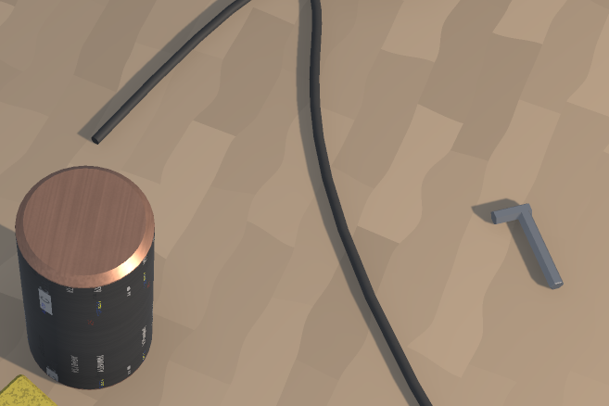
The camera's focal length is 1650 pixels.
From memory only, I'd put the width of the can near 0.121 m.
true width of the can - 0.063 m
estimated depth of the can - 0.758 m
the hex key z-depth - 0.896 m
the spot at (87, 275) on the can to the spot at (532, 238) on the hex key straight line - 0.278 m
